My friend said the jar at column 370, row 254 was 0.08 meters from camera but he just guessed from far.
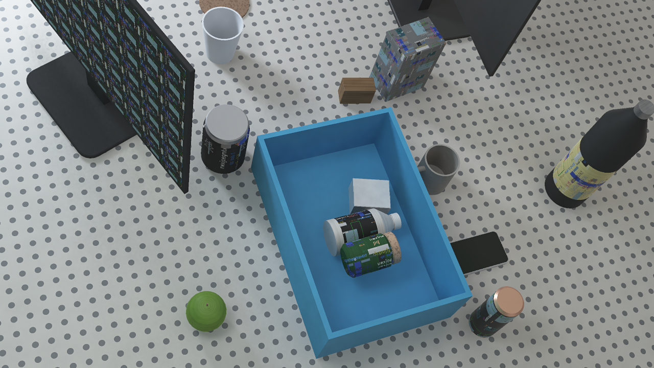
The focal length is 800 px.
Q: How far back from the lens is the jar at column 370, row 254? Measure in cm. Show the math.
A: Physical span ≈ 6.0 cm
Edge pixels: (365, 237), (375, 270)
Span in the image = √((375 − 365)² + (270 − 237)²) = 34 px
Depth = focal length × physical span ÷ span in the image = 800 × 6.0 ÷ 34 = 141.2 cm
